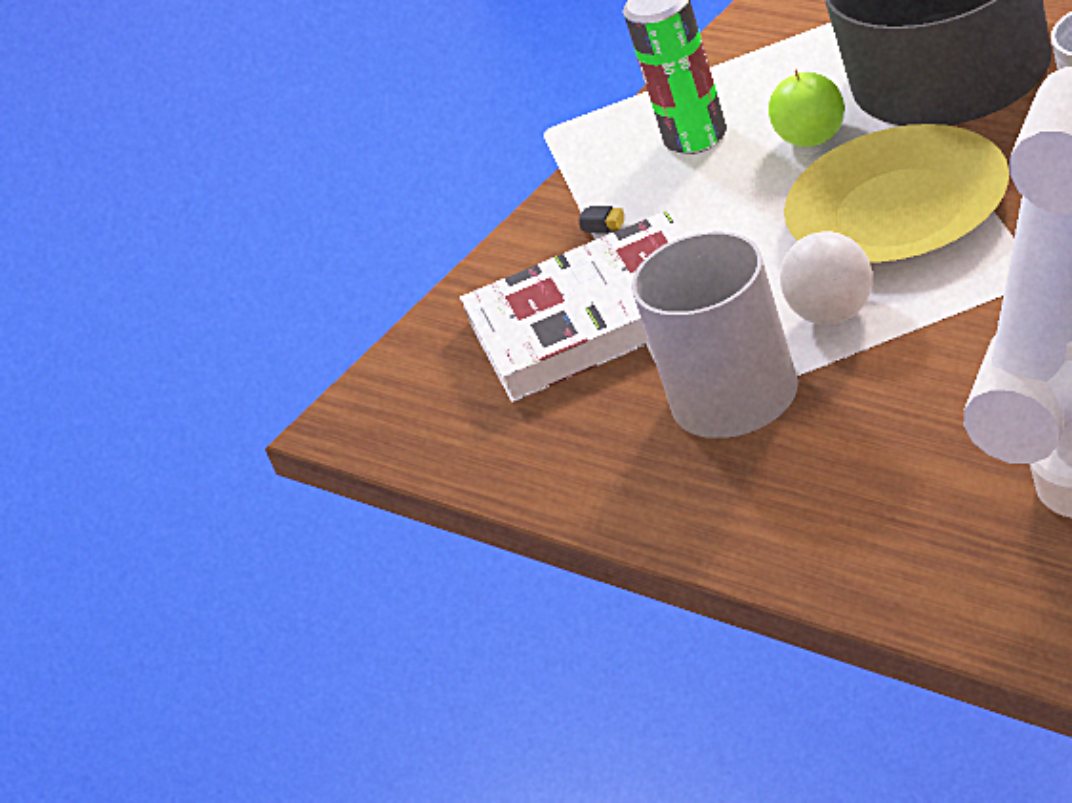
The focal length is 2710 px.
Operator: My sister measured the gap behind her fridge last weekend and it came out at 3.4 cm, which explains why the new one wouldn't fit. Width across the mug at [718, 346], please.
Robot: approx. 9 cm
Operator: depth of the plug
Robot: approx. 210 cm
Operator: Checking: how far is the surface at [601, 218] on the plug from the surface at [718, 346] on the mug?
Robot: approx. 30 cm
